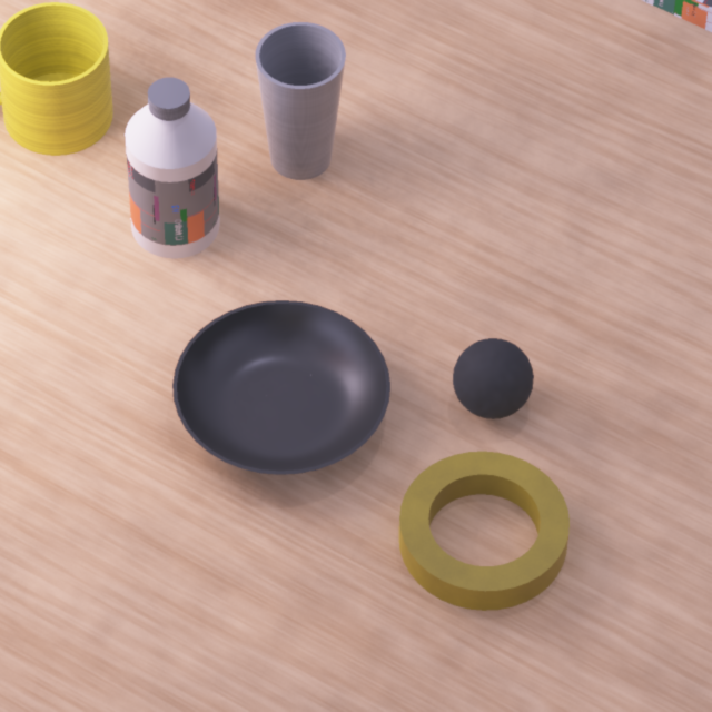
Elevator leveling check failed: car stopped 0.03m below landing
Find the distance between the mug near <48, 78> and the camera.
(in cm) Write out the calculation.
Actual span ≈ 11.1 cm
Endpoints: (1, 29), (105, 132)
Apparent span = sqrt((105 - 1)^2 + (132 - 29)^2) = 146 px
Focal length ≈ 3270 px
Depth = focal length * actual span / apparent span = 3270 * 11.1 / 146 = 248.6 cm
